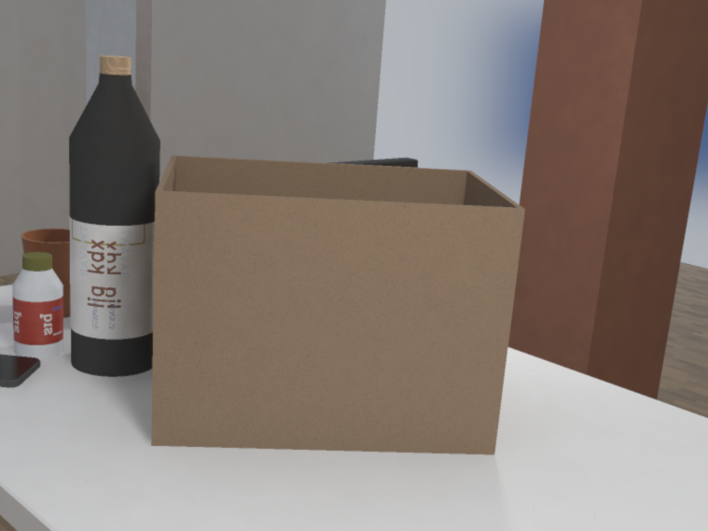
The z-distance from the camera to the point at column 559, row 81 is 206.3 cm.
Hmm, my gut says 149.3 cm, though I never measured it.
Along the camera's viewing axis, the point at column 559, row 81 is 206.3 cm out.
